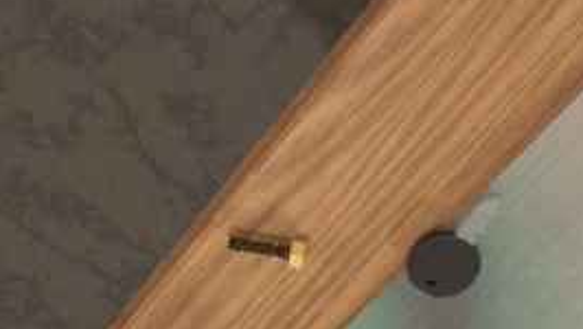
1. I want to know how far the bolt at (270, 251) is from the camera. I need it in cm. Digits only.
29.2
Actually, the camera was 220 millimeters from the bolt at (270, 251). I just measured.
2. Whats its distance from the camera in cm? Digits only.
22
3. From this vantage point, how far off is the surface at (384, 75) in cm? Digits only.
20.2
